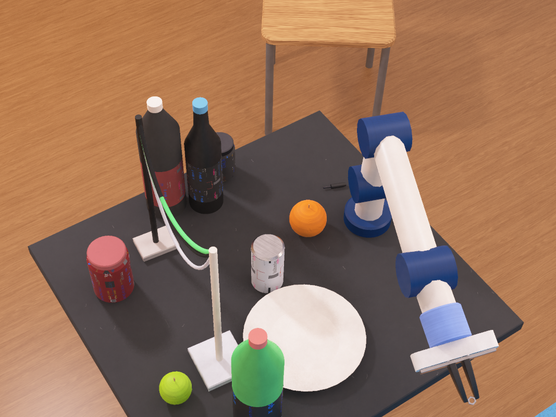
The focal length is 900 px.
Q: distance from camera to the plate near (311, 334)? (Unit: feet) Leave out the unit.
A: 6
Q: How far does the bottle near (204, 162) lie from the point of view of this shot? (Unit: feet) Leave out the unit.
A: 6
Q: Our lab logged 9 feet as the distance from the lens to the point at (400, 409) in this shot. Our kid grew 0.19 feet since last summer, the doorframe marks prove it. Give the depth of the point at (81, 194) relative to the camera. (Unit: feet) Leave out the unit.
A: 11
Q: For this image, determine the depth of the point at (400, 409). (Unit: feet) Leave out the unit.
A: 9
